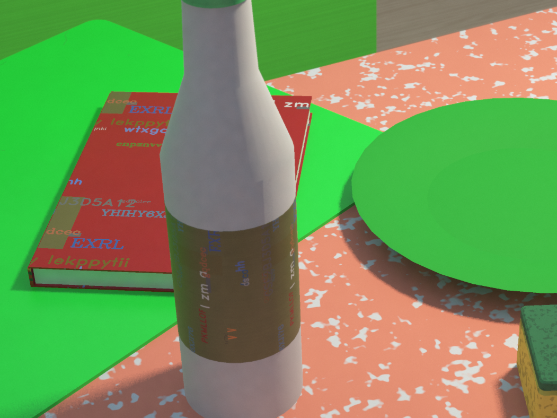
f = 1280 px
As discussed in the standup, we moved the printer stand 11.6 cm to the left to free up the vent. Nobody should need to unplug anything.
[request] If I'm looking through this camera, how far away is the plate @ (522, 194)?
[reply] I'd say 77.1 cm.
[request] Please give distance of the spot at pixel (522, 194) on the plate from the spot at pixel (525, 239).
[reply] roughly 4.7 cm
